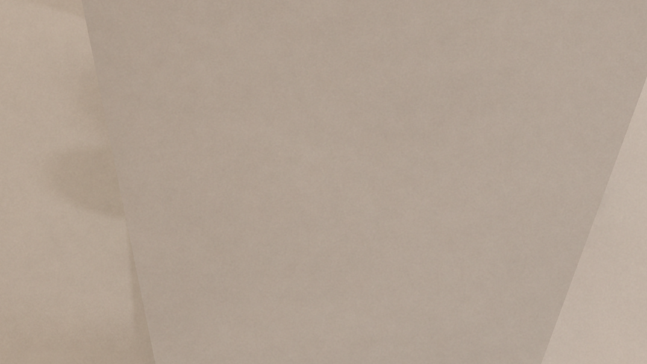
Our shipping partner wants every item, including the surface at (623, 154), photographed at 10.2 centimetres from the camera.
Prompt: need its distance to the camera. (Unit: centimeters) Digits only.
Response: 77.8

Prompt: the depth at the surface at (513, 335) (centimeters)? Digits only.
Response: 62.9

